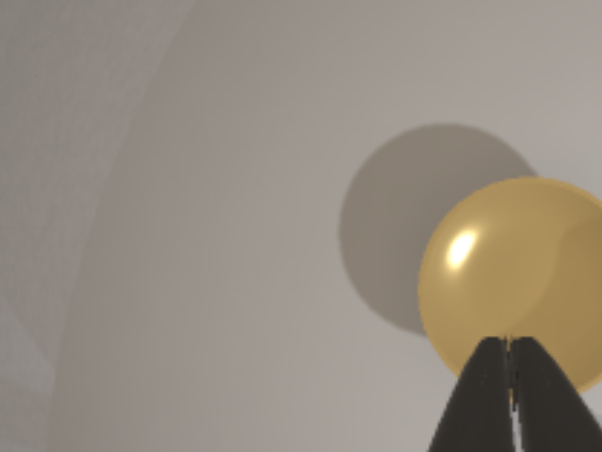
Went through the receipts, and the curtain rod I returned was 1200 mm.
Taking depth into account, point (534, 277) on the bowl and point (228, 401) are 223 mm apart.
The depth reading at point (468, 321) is 243 mm.
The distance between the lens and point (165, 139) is 384 mm.
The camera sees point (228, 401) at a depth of 329 mm.
